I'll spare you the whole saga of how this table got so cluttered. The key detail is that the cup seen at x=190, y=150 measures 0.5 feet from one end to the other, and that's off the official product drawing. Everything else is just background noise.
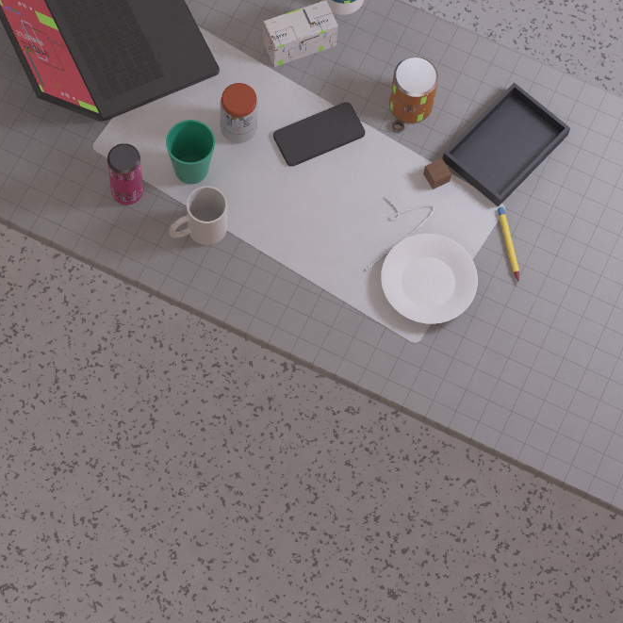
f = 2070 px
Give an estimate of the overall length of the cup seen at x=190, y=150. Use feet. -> 0.5 feet
